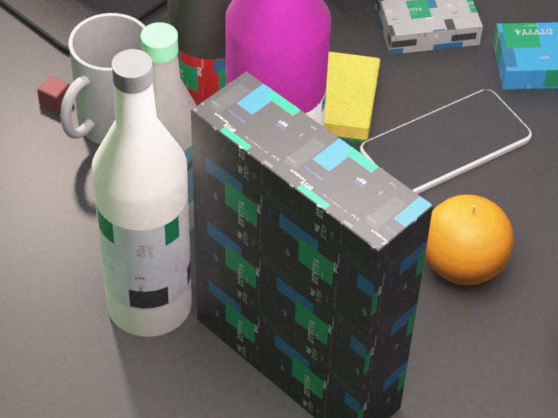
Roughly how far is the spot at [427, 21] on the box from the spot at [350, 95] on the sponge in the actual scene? I'd say 5.3 inches.
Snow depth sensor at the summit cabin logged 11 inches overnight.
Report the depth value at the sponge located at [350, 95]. 58.1 inches, roughly.
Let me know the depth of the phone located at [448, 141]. Its depth is about 57.7 inches.
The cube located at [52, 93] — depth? I'd say 58 inches.
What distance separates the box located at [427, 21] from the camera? Roughly 60.8 inches.
